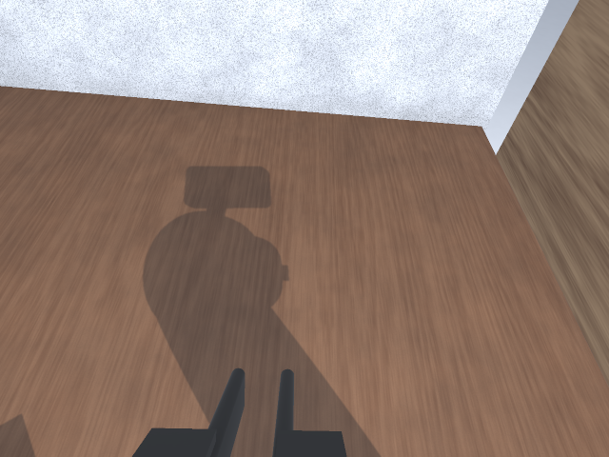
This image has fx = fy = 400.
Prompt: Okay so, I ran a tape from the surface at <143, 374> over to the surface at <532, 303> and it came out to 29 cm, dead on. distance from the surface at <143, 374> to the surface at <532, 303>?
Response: 29 cm

